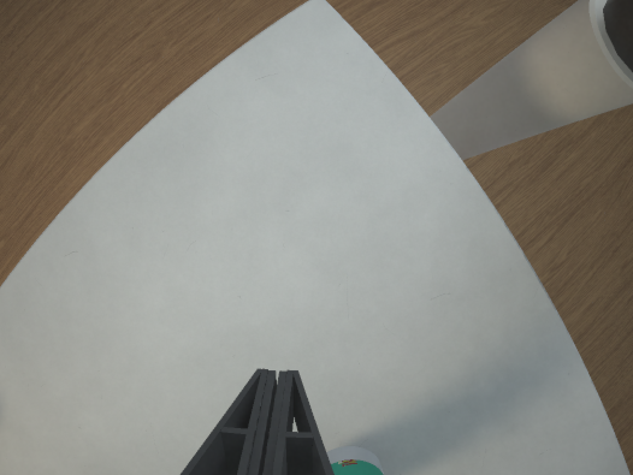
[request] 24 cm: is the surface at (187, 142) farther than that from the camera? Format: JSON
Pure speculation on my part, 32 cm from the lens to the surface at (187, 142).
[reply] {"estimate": false}
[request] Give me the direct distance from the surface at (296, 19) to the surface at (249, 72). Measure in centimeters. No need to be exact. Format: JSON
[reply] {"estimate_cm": 4}
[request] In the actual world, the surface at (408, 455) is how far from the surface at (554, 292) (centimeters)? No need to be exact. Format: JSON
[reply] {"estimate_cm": 111}
